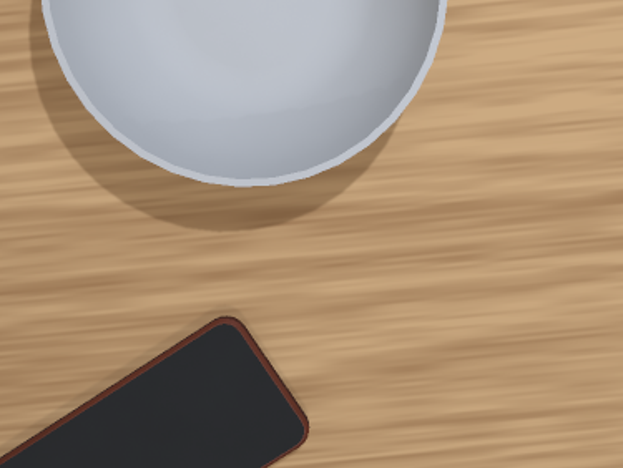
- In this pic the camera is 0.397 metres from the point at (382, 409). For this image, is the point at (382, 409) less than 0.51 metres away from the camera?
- Yes
